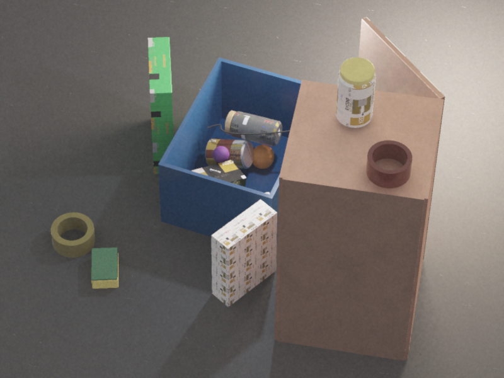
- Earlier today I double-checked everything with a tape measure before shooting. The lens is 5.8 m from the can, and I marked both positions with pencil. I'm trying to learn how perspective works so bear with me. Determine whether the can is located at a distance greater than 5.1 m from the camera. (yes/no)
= Yes.
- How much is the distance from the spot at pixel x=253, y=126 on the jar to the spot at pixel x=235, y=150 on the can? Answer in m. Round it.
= 0.1
